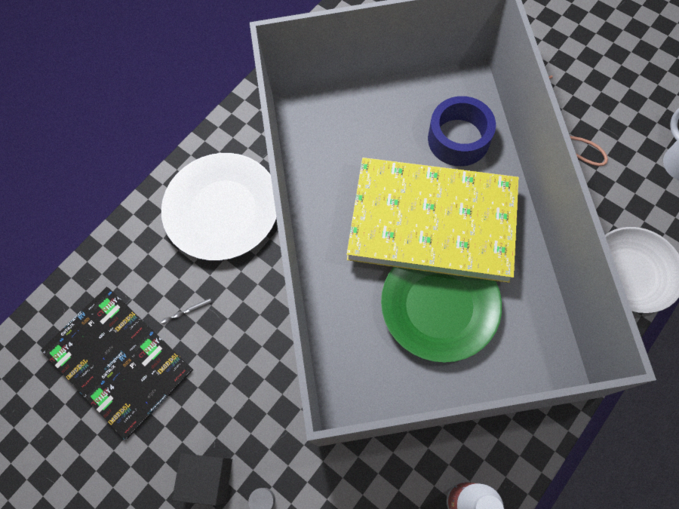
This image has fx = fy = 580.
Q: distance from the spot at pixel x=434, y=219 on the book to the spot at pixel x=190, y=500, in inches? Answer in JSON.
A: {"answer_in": 20.1}
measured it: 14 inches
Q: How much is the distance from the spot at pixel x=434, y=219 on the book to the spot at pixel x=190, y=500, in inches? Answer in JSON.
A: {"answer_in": 14}
